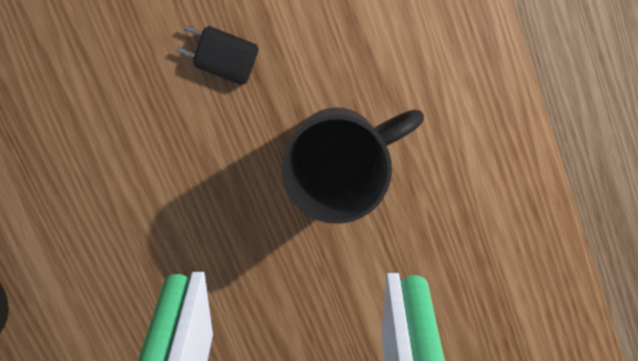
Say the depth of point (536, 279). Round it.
Around 21 inches.
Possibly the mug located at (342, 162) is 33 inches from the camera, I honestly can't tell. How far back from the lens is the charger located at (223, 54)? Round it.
Looks like 19 inches.
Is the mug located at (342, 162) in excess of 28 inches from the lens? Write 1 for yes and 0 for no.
0
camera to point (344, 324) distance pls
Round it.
About 22 inches.
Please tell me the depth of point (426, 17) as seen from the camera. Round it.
I'd estimate 20 inches.
